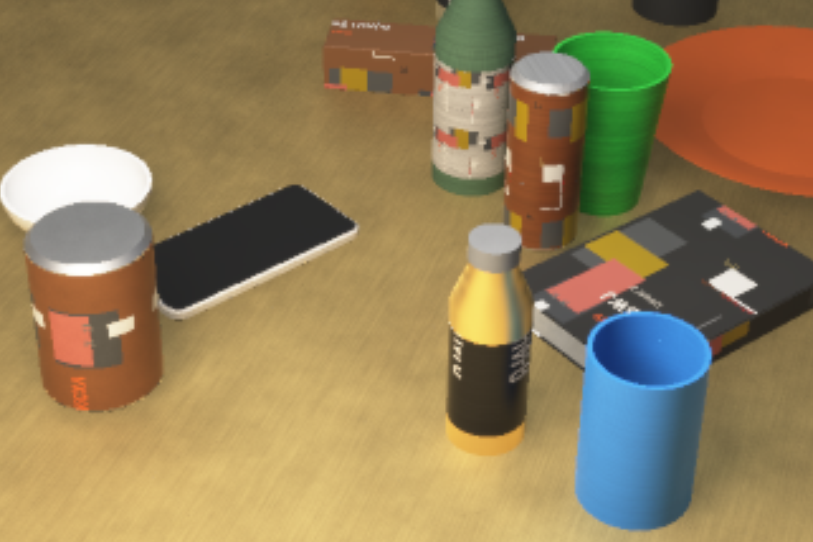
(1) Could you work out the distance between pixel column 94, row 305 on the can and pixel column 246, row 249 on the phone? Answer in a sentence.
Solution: The segment joining pixel column 94, row 305 on the can and pixel column 246, row 249 on the phone has a length of 19.4cm.
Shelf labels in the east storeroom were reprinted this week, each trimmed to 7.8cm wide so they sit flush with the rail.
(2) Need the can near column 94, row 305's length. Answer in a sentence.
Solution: The true length of the can near column 94, row 305, not its pixel size, is 12.5cm.
